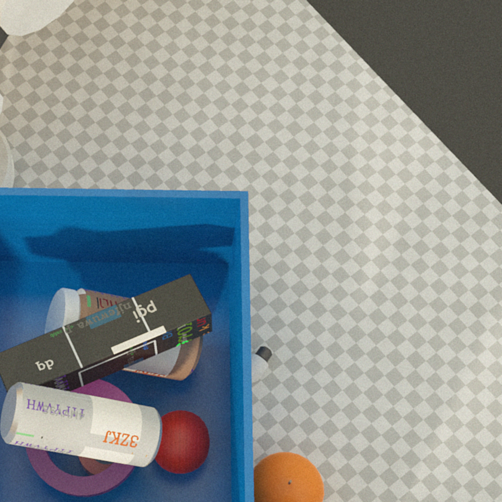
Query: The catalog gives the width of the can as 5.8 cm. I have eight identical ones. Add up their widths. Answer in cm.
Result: 46.4 cm
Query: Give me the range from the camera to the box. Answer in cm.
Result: 127.7 cm
